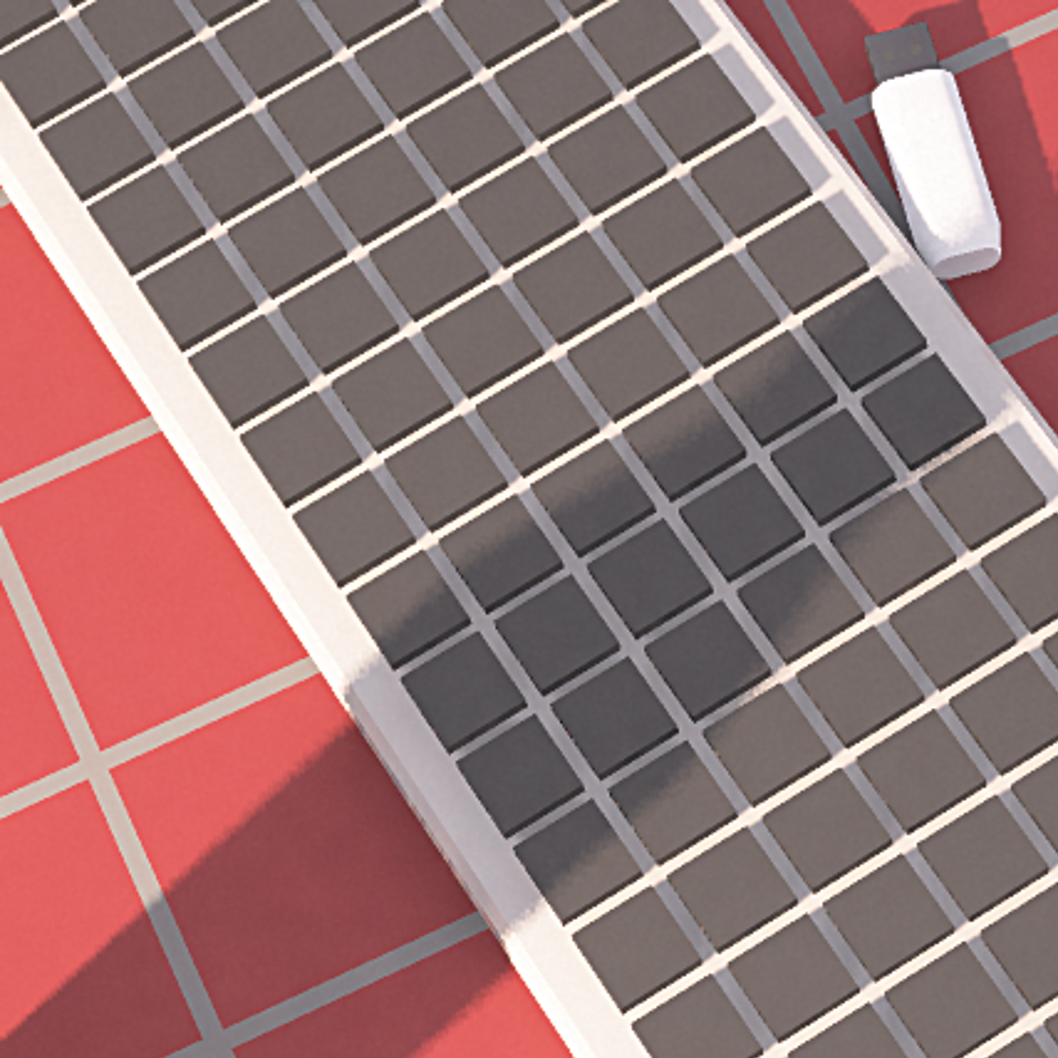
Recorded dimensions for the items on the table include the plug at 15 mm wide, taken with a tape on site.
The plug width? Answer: 15 mm
